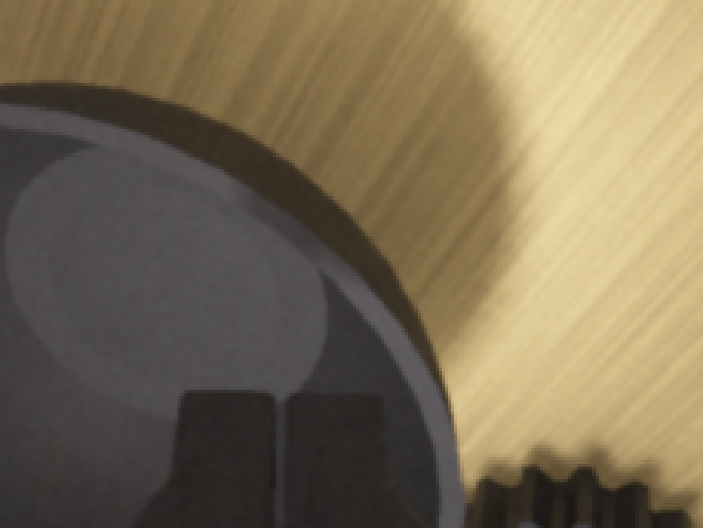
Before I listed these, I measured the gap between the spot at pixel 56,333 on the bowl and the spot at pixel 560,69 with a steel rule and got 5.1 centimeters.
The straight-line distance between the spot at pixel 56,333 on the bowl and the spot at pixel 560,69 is 5.1 centimeters.
